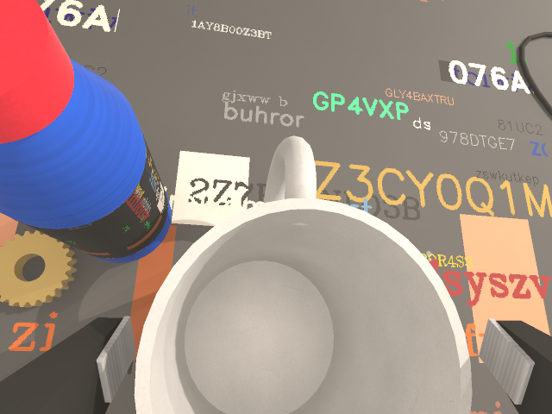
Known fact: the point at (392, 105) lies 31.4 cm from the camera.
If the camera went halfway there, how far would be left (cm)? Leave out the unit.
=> 15.7
